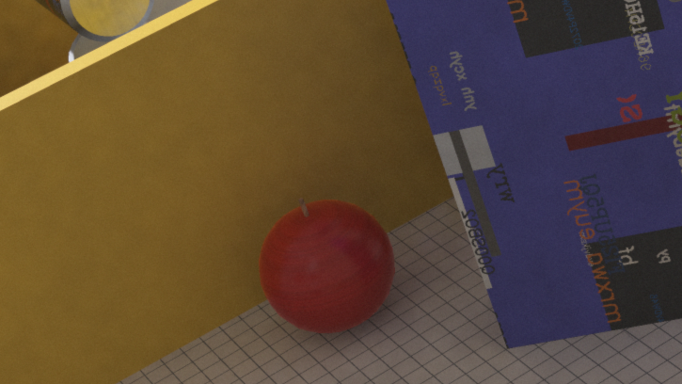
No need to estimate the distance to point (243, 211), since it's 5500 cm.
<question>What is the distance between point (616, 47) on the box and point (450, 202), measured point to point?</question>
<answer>24.9 cm</answer>
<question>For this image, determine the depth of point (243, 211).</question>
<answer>About 110.6 cm, going by the photo. Is 5500 cm a typo?</answer>
